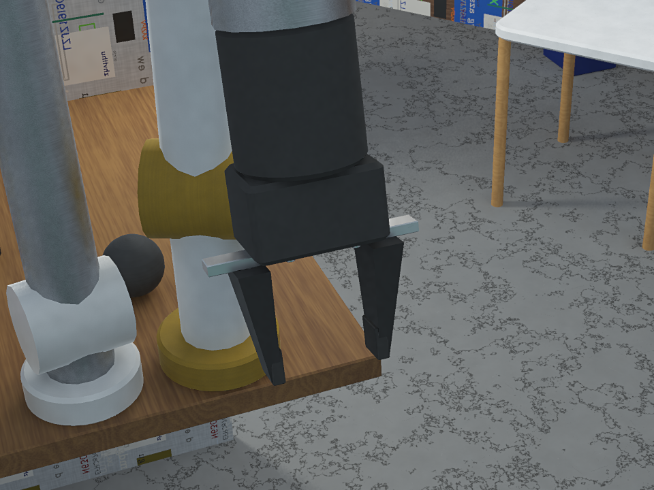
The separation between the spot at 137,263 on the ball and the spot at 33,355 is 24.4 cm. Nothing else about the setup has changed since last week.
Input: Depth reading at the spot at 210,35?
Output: roughly 126.3 cm
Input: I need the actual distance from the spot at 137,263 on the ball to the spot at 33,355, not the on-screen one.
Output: 24.4 cm
